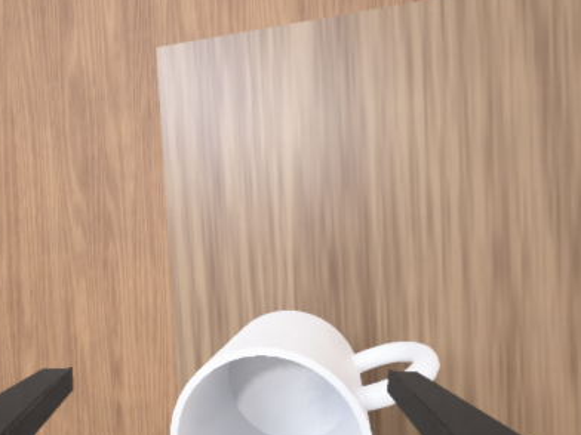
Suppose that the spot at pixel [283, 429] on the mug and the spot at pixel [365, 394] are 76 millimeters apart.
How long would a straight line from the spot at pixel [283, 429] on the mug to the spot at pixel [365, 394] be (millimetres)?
76 millimeters

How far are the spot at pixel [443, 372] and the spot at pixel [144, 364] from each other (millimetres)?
140 millimeters

